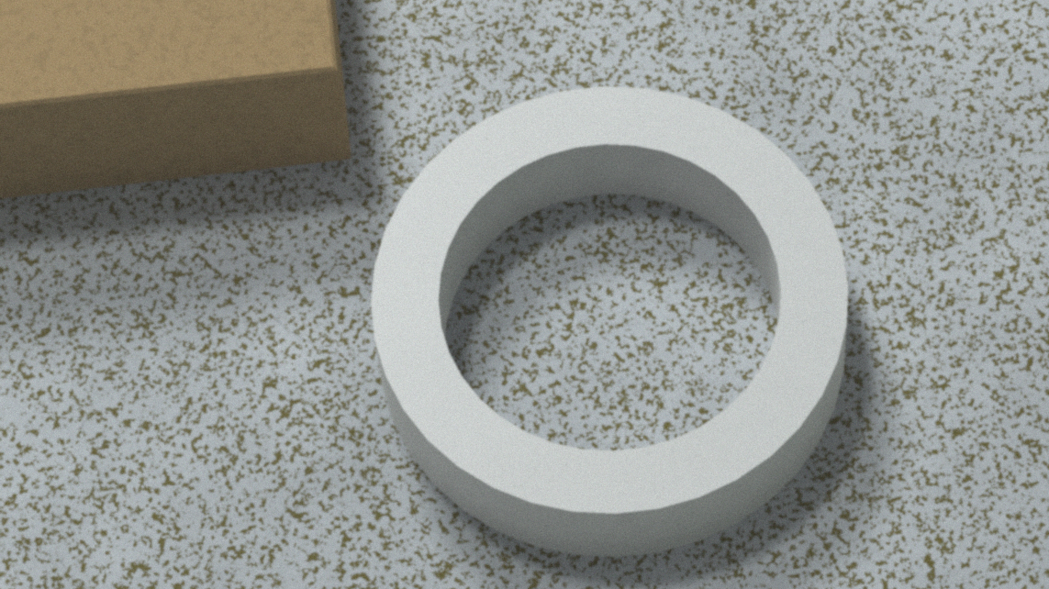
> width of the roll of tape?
It's about 4.1 inches across.
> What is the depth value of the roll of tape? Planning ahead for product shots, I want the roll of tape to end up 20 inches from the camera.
It's roughly 38.8 inches from the lens.
